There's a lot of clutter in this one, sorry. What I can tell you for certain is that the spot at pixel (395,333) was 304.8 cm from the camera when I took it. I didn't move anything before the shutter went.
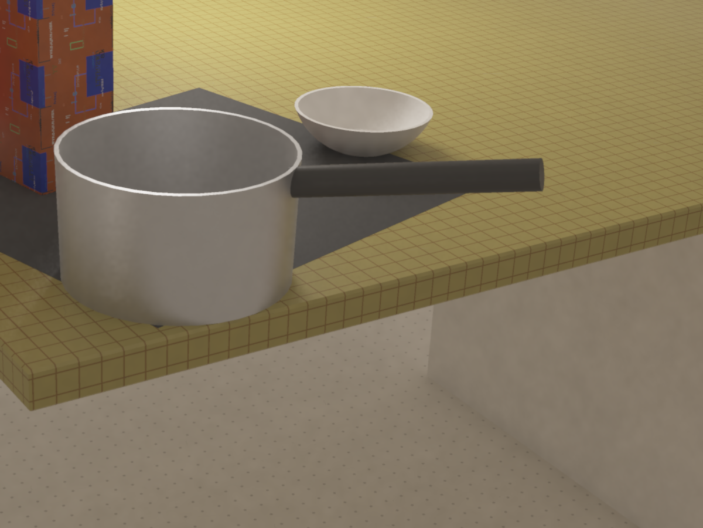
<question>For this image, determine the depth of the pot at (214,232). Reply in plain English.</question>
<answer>106.5 cm from the camera.</answer>
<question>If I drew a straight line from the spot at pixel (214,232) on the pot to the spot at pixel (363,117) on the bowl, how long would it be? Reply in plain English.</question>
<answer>I get 45.6 cm.</answer>
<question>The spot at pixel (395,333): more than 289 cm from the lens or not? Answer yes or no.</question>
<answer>yes</answer>
